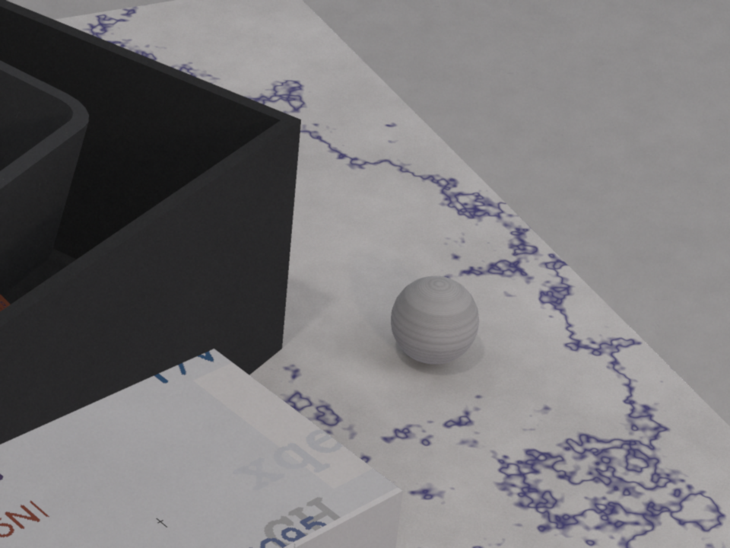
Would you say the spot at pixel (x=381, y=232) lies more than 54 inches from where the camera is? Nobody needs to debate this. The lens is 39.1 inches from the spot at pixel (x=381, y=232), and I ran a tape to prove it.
No.
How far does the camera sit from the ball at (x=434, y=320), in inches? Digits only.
35.2
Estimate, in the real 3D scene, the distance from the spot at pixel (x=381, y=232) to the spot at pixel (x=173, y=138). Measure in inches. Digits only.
5.3
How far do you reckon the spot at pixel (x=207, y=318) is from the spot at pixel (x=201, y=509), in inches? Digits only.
16.9
